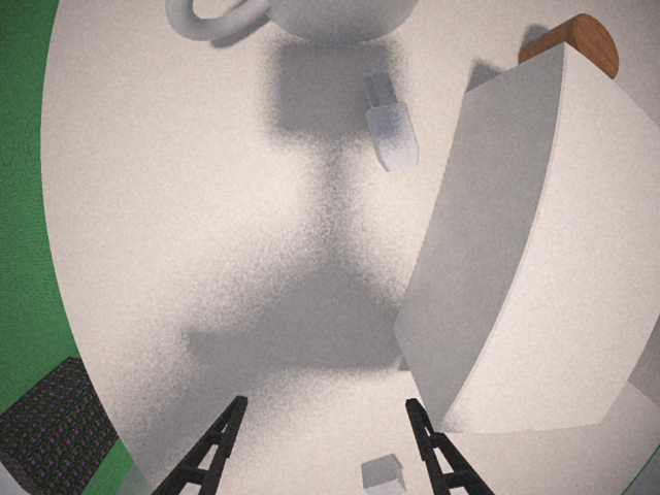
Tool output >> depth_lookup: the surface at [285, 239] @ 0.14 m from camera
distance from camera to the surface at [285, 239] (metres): 0.14
